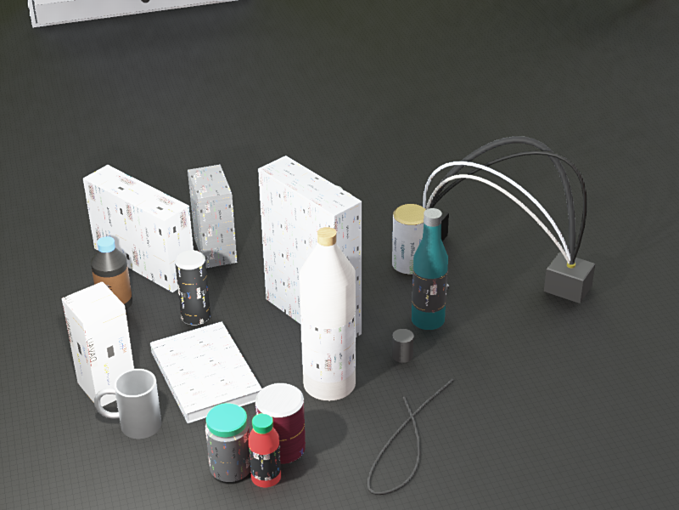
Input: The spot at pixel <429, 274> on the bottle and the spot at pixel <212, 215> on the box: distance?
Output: That's roughly 0.43 m.
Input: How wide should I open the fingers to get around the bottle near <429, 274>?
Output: It's about 0.06 m across.
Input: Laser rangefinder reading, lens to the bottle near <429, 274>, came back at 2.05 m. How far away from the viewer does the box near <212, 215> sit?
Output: Depth: 2.21 m.
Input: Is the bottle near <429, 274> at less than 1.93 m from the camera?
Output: No
